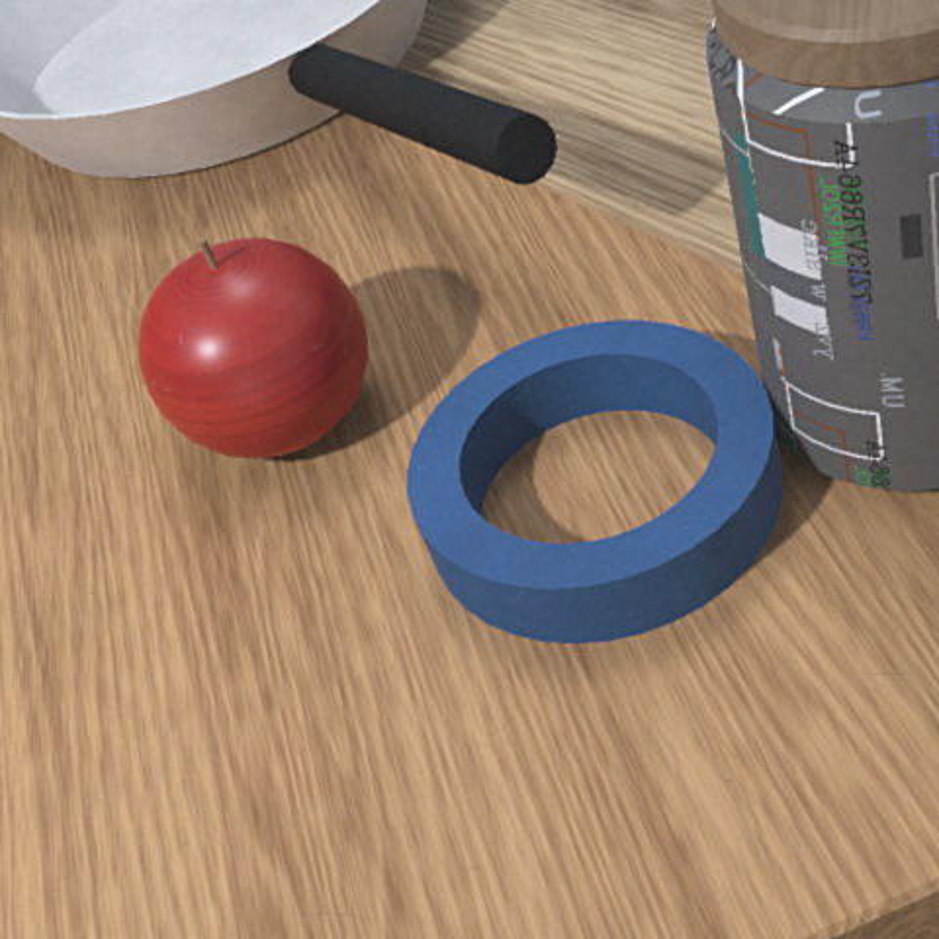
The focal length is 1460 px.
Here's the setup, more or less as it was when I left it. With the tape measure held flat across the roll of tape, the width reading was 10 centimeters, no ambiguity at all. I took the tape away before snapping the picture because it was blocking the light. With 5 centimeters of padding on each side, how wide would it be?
20 centimeters
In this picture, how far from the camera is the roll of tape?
37.3 centimeters
